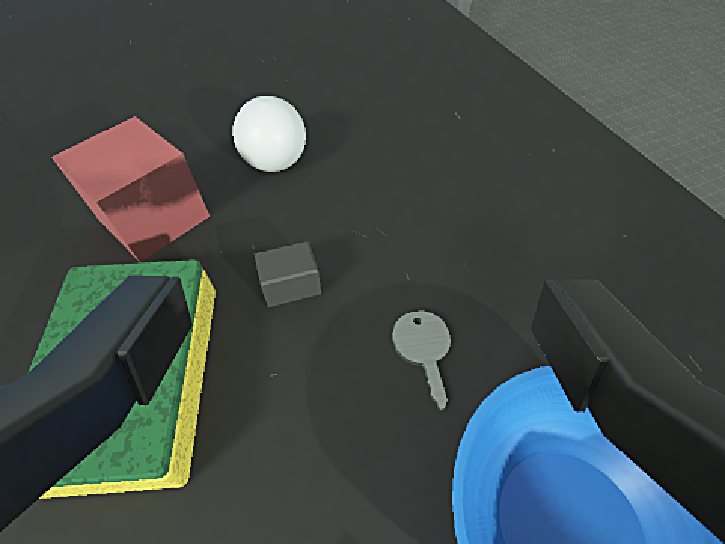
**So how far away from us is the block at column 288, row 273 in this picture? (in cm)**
18.7

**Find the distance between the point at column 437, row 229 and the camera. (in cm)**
23.2

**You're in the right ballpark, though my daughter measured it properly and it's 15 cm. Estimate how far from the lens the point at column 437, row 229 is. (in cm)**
15

